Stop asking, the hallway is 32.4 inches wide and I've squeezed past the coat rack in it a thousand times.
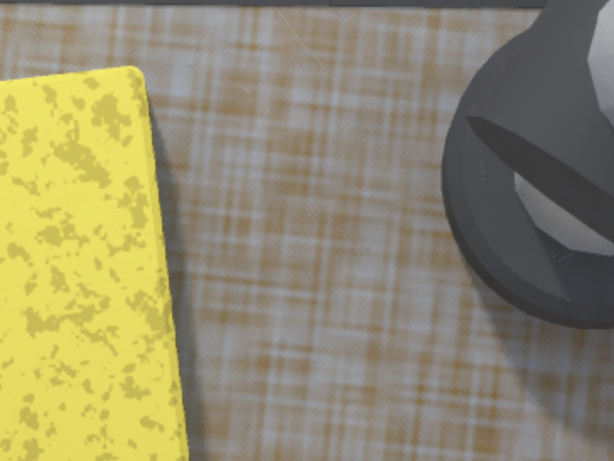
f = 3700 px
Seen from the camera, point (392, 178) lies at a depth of 38.4 inches.
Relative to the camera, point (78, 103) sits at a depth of 37.3 inches.
